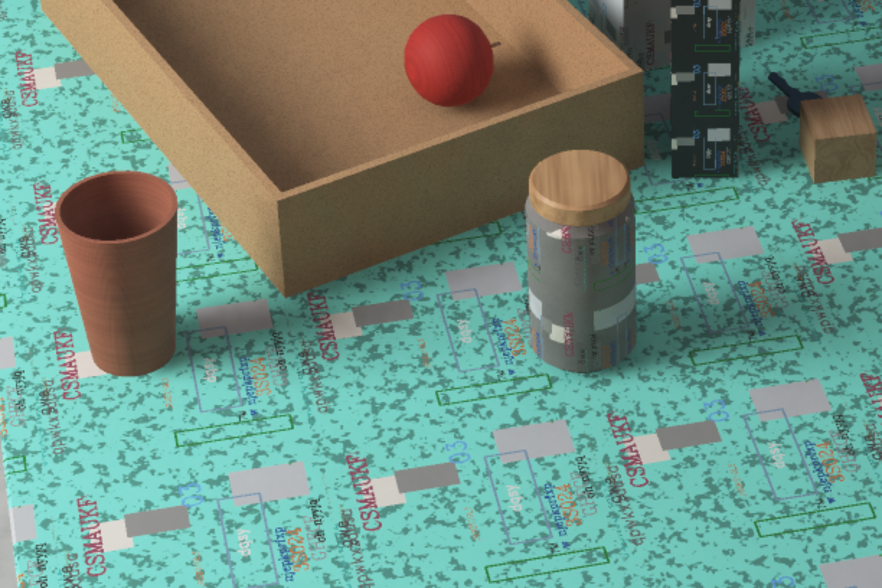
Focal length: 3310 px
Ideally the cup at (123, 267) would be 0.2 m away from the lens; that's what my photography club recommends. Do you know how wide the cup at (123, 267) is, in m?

Around 0.06 m across.

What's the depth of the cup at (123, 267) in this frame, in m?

Estimated at 1.92 m.

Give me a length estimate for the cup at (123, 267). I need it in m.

0.12 m, roughly.

